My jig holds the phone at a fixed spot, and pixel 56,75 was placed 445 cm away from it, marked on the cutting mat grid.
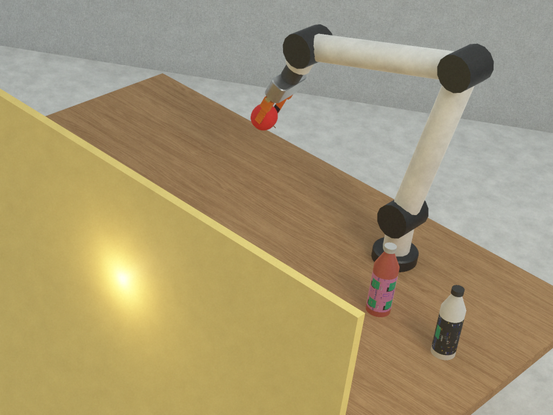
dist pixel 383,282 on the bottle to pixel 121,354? From pixel 383,282 on the bottle to pixel 121,354 it is 59 cm.
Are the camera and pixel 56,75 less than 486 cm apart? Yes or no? Yes.
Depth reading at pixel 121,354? The depth of pixel 121,354 is 223 cm.
